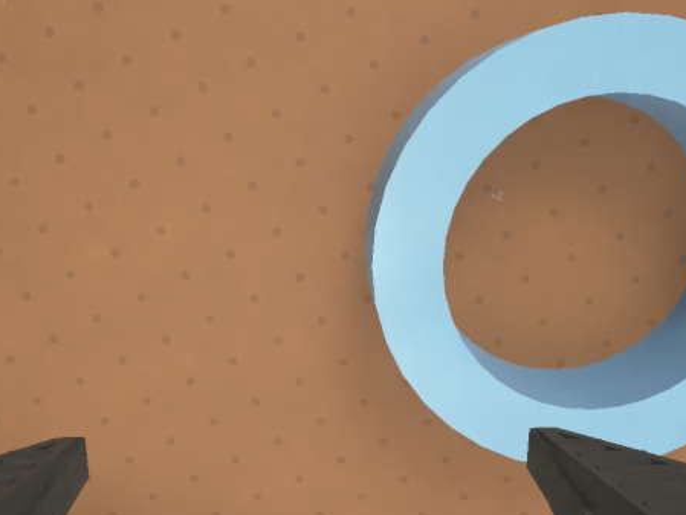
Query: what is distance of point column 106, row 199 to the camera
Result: 16 centimeters.
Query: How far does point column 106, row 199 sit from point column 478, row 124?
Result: 9.7 centimeters.
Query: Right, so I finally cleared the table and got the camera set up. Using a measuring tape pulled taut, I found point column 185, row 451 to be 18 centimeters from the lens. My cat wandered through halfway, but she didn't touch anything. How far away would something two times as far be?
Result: 36 centimeters.
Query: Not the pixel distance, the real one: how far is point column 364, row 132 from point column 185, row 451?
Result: 10.6 centimeters.
